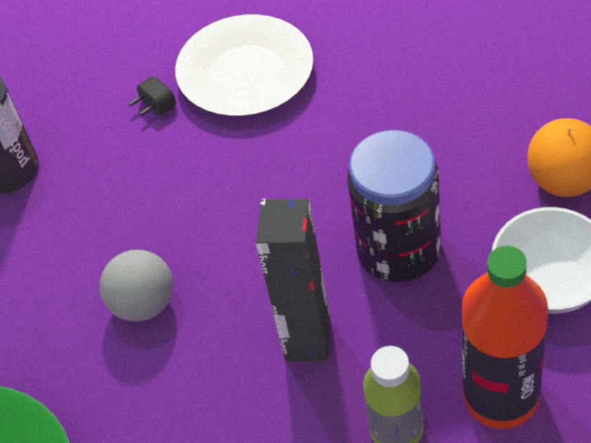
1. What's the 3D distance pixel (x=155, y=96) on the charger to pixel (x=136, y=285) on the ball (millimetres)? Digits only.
258
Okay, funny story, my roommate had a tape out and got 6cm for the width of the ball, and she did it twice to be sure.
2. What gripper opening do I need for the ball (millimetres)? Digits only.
60
